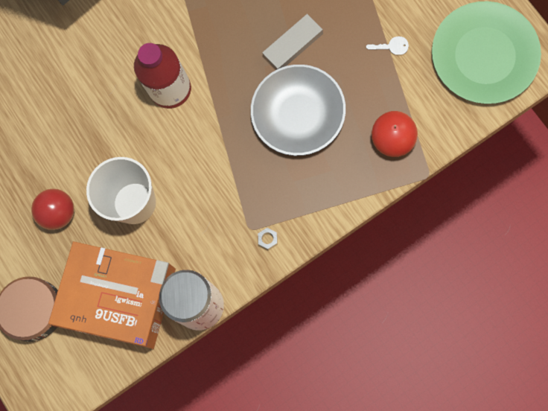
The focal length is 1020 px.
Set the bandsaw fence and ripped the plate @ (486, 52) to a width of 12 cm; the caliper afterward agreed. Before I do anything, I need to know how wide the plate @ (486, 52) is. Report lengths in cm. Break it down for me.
Actual size = 12.0 cm (from the question)
No estimate is needed, so the answer is 12.0 cm.
